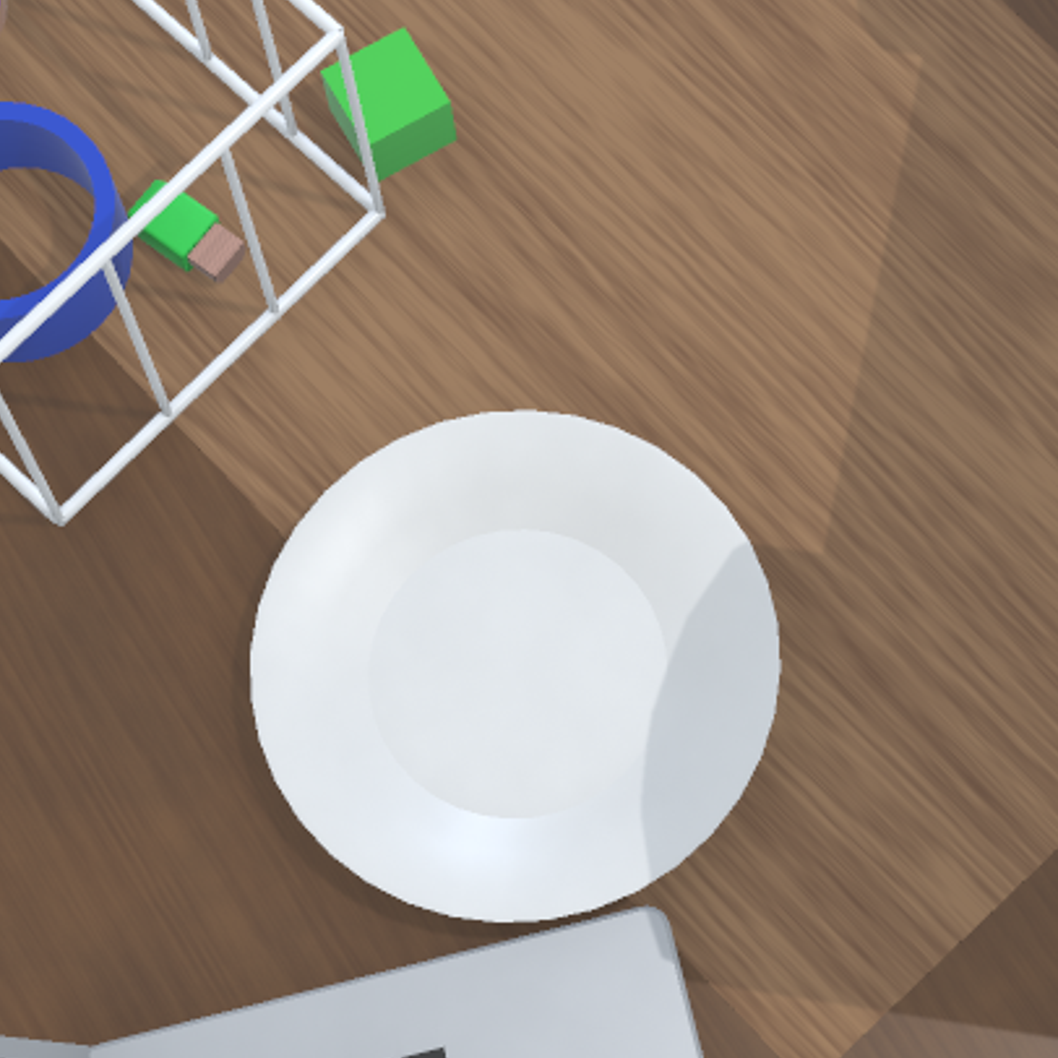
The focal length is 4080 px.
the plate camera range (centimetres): 156
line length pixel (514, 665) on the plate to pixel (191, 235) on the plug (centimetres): 22
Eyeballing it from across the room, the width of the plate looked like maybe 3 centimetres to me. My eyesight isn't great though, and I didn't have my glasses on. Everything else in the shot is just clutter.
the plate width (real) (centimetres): 20
